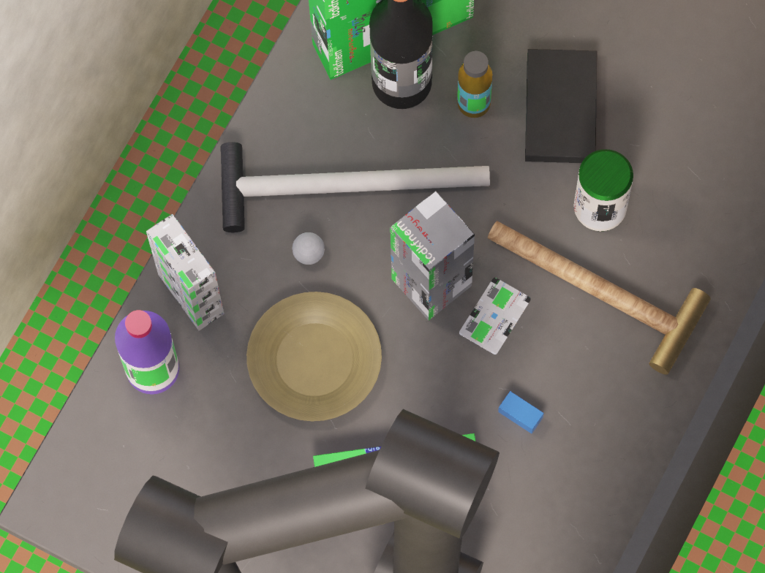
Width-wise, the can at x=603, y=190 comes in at 0.06m.
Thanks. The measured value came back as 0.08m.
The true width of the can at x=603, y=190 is 0.08m.
